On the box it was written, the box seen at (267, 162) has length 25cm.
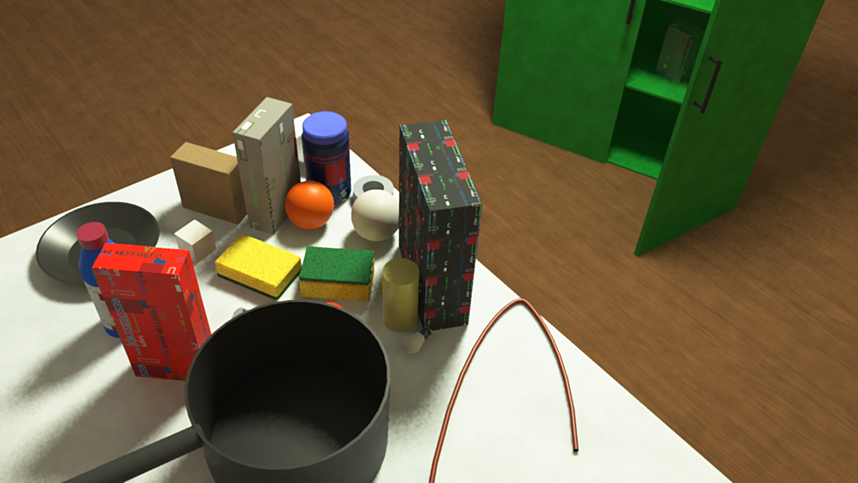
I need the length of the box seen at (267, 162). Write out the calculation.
True span ~ 25.0 cm (from the question)
So the length is 25.0 cm.
